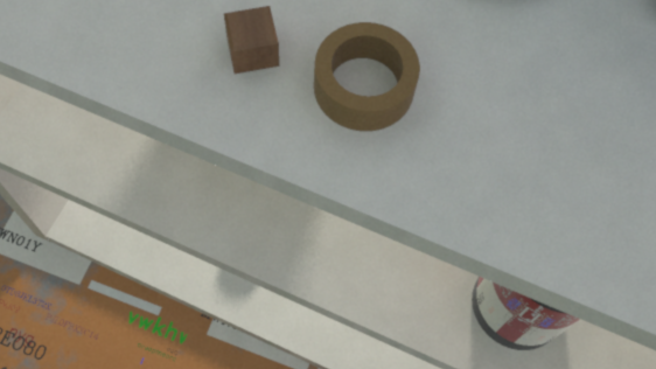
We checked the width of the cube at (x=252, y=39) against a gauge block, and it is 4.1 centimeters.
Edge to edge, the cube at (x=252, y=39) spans 4.1 centimeters.
